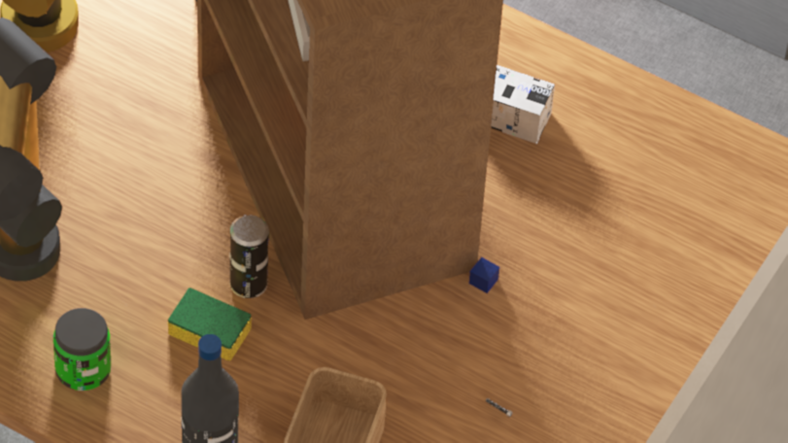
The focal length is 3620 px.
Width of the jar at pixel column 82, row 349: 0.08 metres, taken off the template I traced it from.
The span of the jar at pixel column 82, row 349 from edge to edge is 0.08 metres.
